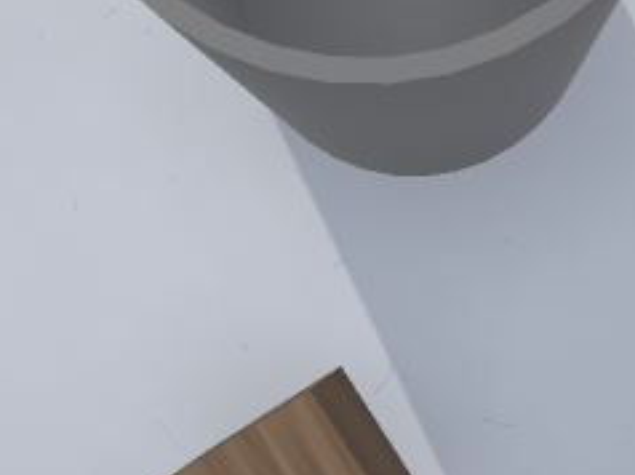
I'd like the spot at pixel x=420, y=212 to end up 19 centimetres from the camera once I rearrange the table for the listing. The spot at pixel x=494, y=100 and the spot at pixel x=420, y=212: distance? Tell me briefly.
About 7 centimetres apart.

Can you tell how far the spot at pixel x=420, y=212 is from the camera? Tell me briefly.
Roughly 18 centimetres.

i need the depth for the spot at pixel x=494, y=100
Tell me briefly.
I'd estimate 12 centimetres.

